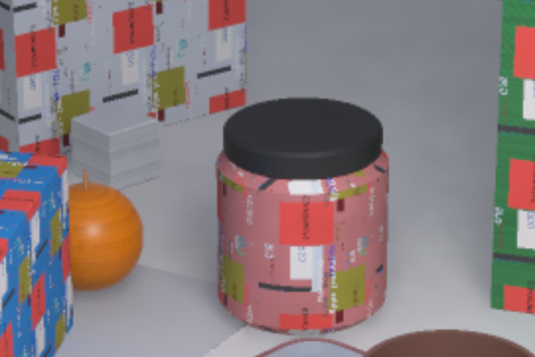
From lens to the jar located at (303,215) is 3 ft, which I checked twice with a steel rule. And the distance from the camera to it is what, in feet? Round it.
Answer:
3 ft
